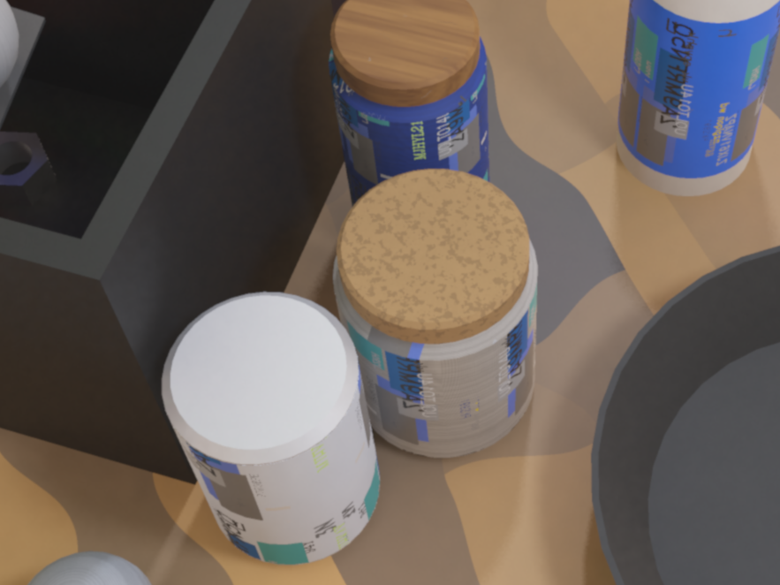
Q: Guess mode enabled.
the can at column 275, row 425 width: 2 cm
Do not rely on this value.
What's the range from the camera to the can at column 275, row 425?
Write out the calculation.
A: Actual size ≈ 7.2 cm
Opposite edges: (192, 467), (362, 388)
Apparent size = √((362 − 192)² + (467 − 388)²) = 187 px
Focal length ≈ 1420 px
Depth = focal length × actual size / apparent size = 1420 × 7.2 / 187 = 54.7 cm
